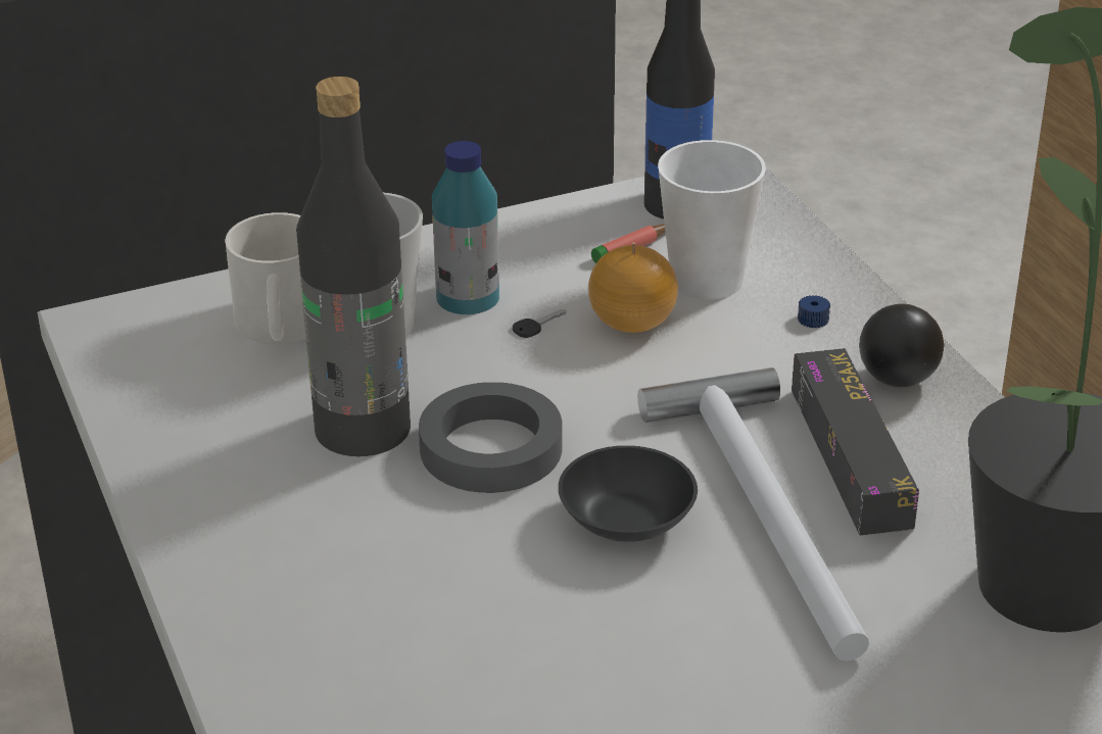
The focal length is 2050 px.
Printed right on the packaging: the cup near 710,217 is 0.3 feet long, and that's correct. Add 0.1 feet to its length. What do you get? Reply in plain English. That would be 0.4 feet.
